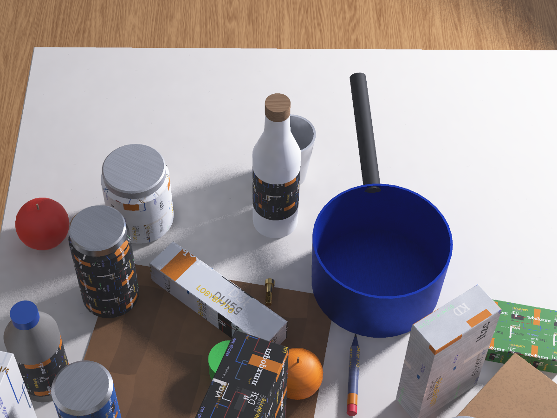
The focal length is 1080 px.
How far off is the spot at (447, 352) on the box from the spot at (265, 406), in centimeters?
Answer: roughly 22.6 cm
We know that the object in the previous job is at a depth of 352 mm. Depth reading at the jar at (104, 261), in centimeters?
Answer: roughly 124.5 cm
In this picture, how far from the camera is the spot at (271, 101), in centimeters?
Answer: roughly 126.3 cm
